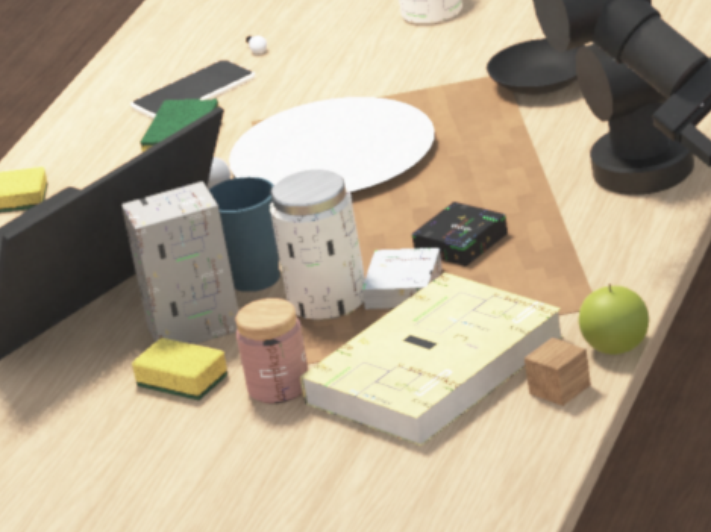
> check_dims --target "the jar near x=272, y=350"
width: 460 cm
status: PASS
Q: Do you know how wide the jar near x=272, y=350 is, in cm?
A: 460 cm can't be right. It looks like about 7 cm.
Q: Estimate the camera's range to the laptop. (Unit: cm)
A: Around 318 cm.
